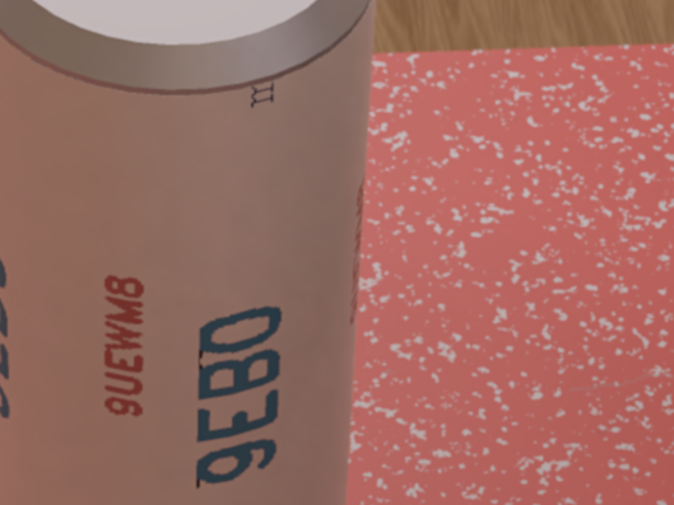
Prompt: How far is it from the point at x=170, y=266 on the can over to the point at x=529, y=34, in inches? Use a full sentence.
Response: The point at x=170, y=266 on the can and the point at x=529, y=34 are 67 inches apart.

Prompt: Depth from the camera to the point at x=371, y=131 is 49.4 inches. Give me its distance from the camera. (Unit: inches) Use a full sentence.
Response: The scene depth at the point at x=371, y=131 is 49.4 inches.

